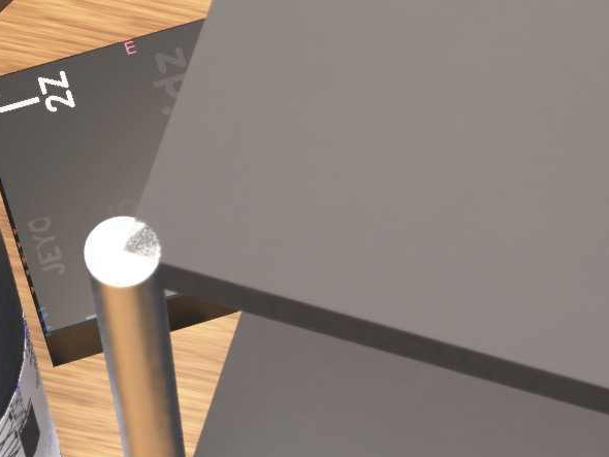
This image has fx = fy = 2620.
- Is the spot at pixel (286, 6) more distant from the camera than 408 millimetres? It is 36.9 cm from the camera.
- no
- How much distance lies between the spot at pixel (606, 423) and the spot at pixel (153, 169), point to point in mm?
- approx. 156 millimetres
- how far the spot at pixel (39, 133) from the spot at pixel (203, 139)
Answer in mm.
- approx. 288 millimetres
